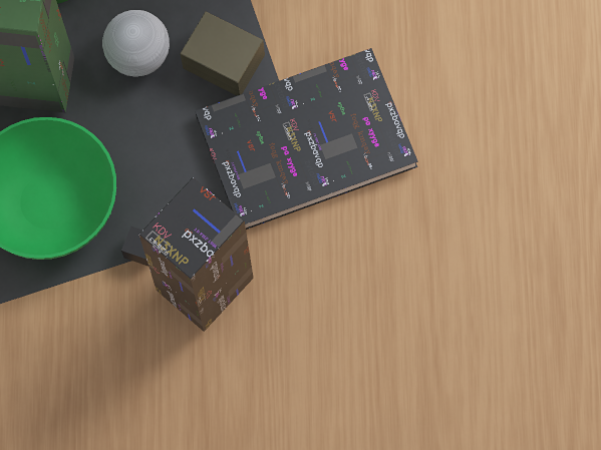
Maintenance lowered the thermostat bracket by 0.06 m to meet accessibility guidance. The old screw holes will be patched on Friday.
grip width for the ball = 0.07 m.
